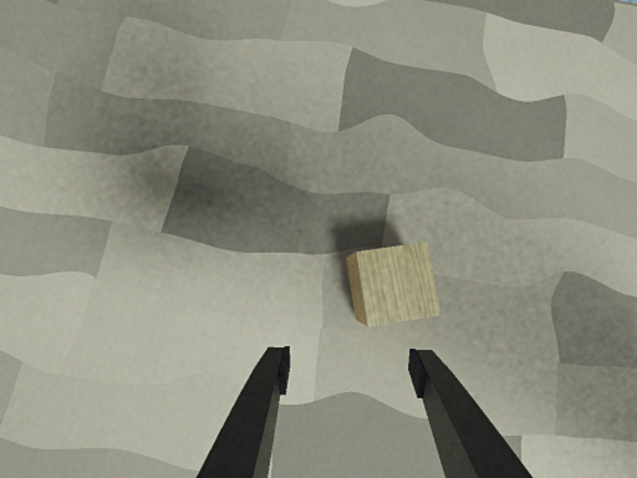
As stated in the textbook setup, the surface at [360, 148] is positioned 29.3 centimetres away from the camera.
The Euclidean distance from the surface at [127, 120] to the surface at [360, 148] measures 18.3 centimetres.
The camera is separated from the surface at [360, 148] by 29.3 centimetres.
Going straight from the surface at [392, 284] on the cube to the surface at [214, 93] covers 20.2 centimetres.
